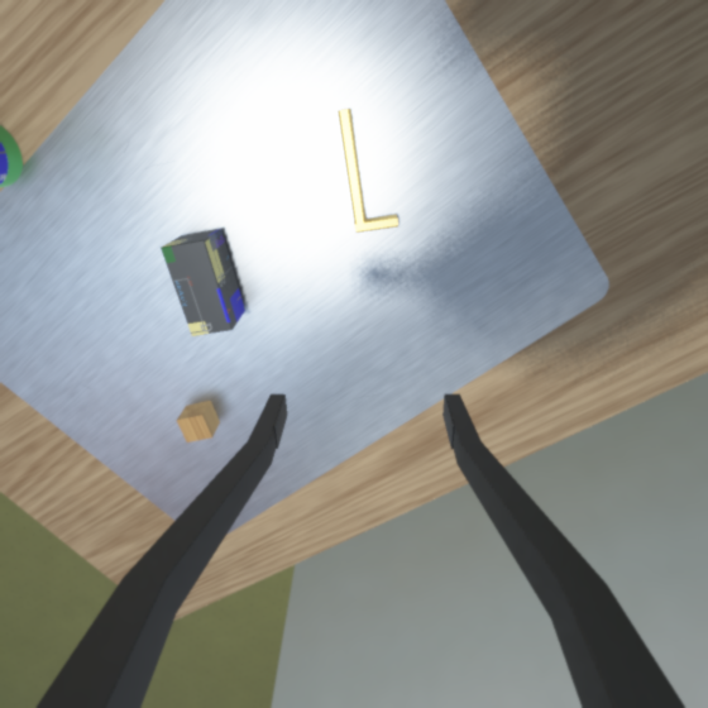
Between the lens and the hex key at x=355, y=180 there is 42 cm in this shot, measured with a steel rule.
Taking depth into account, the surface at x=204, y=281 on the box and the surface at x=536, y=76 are 33 cm apart.
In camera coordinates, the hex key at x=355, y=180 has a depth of 42 cm.
